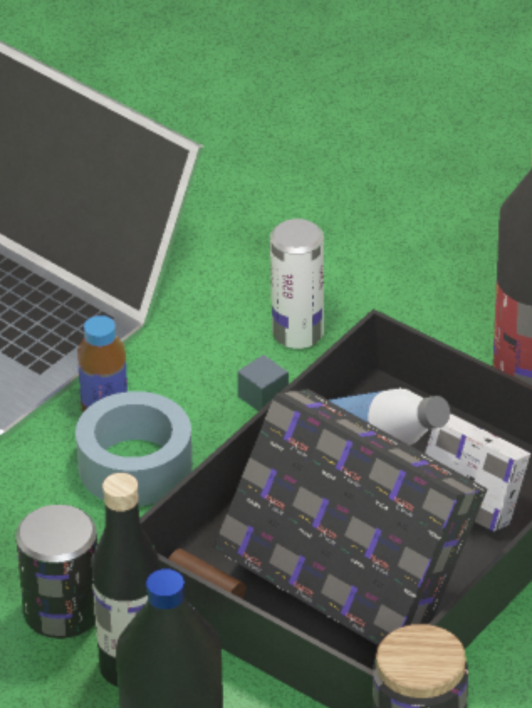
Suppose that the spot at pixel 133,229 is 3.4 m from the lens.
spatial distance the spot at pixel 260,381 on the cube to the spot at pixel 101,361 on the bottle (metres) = 0.16
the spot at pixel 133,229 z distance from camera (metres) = 3.4
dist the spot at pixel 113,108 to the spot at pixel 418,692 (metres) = 0.8
